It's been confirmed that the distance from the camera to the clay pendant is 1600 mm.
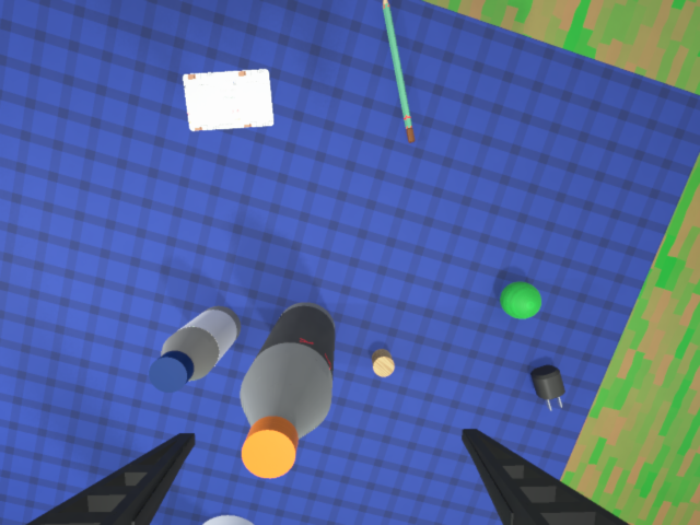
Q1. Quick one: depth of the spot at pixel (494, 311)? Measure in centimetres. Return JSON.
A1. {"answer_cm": 38.5}

